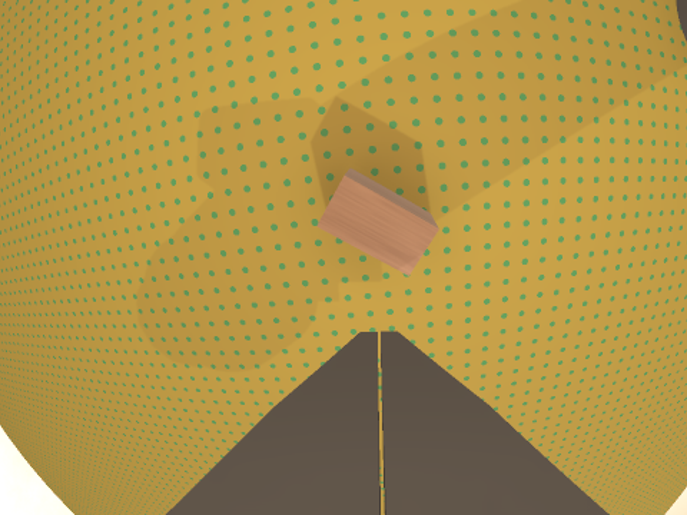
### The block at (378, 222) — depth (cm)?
16.7 centimeters

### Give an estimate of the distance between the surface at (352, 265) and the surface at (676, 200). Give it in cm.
23.2 centimeters

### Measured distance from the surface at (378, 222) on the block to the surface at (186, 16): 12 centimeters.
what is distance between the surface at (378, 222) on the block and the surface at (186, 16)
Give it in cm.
12 centimeters

